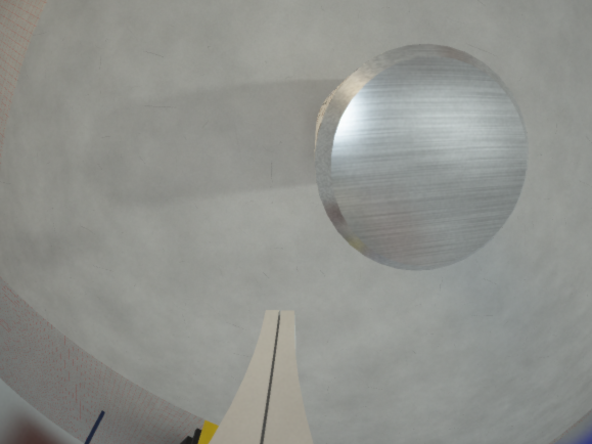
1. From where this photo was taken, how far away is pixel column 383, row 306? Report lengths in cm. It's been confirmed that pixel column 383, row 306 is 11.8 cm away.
11.8 cm
